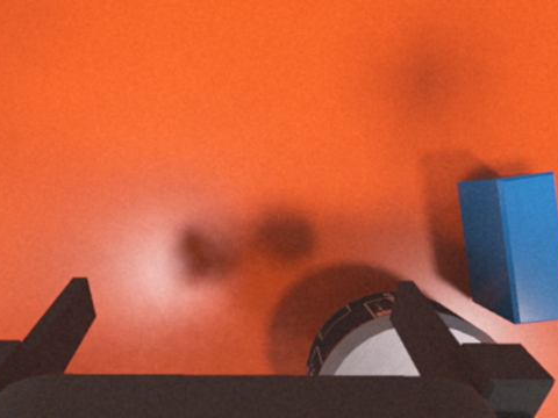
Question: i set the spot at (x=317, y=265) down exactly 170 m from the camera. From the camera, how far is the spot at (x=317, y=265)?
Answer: That 170 m doesn't fit this picture. I'd estimate 166 millimetres.

